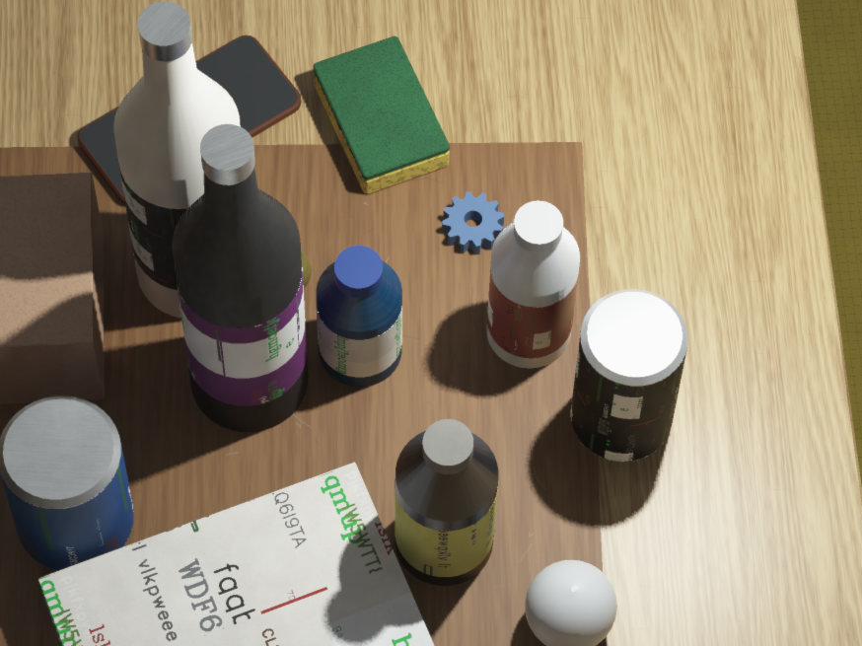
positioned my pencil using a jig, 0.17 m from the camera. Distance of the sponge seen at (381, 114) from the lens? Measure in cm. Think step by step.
Real size ≈ 6.5 cm
Edges: (337, 134), (424, 94)
Apparent size = √((424 − 337)² + (134 − 94)²) = 96 px
Focal length ≈ 3000 px
Distance = focal length × real size ÷ apparent size = 3000 × 6.5 ÷ 96 = 203.1 cm
